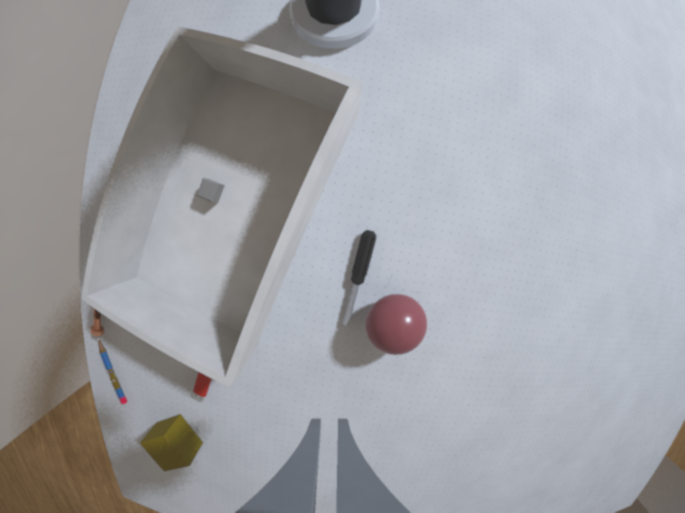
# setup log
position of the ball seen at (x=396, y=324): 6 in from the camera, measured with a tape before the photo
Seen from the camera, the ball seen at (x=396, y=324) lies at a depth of 6 in.
